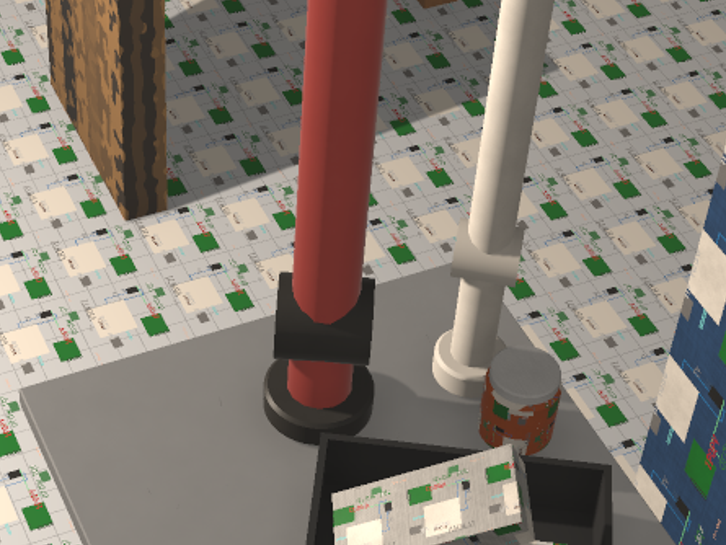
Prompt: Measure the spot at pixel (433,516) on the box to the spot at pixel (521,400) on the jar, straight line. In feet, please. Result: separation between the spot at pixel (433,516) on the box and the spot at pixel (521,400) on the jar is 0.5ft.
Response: 0.5ft.

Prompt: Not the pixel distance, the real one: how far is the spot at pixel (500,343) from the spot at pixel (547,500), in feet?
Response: Around 0.5ft.

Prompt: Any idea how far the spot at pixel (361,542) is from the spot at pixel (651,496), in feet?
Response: Around 2.5ft.

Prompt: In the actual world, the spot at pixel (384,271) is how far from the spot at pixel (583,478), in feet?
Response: Around 3.2ft.

